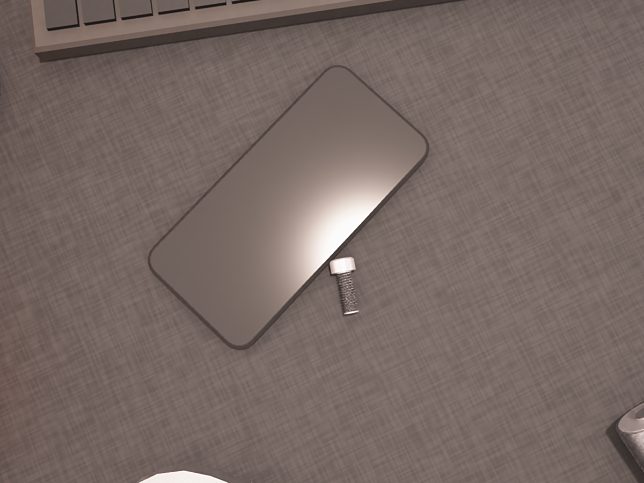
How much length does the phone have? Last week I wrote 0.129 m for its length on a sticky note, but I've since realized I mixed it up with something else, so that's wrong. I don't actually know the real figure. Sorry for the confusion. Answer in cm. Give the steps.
Distance from the camera ≈ 31.4 cm
Endpoints: (190, 309), (388, 103)
Size in the image = √((388 − 190)² + (309 − 103)²) = 286 px
Focal length ≈ 620 px
True size = distance from the camera × size in the image ÷ focal length = 31.4 × 286 ÷ 620 = 14.5 cm
